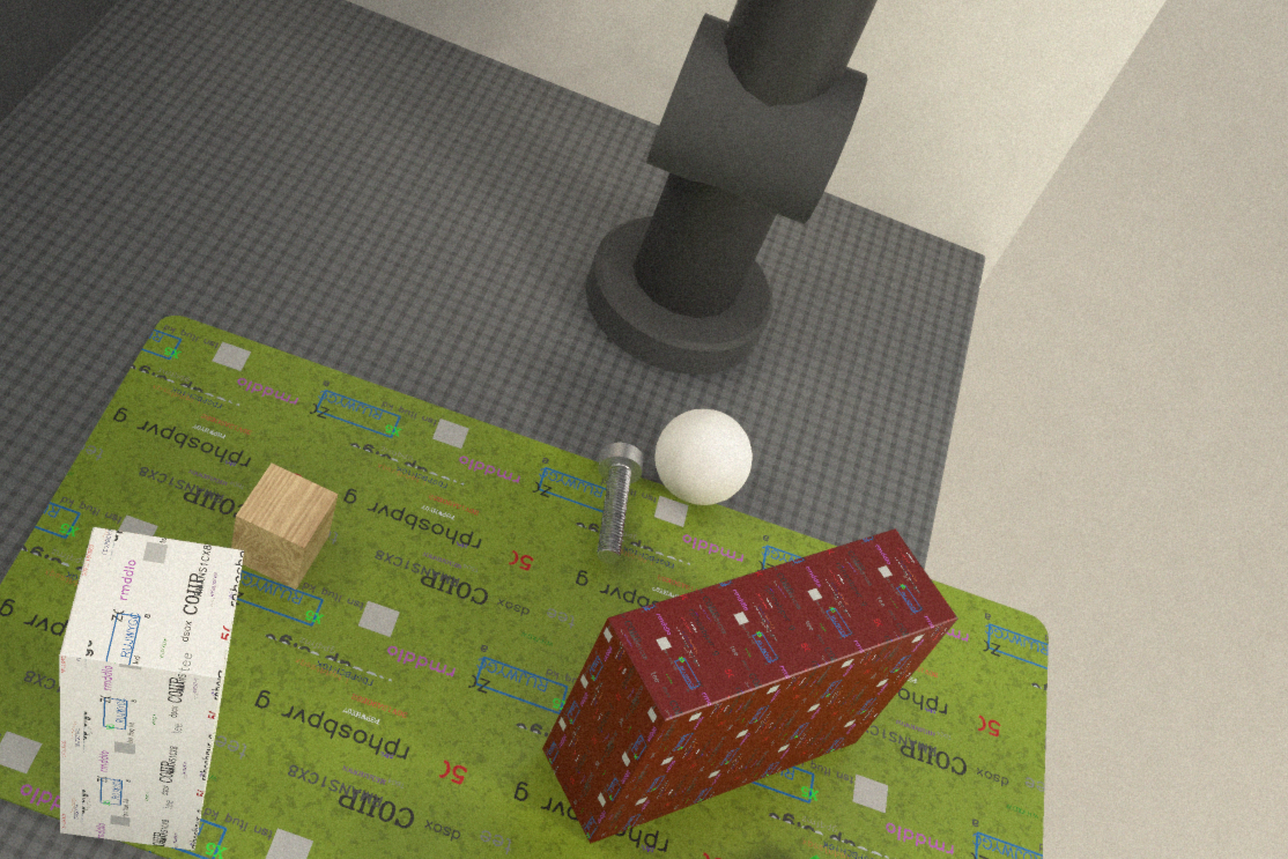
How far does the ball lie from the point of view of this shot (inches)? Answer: 41 inches
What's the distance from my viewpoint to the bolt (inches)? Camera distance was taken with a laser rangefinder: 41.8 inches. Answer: 41.8 inches
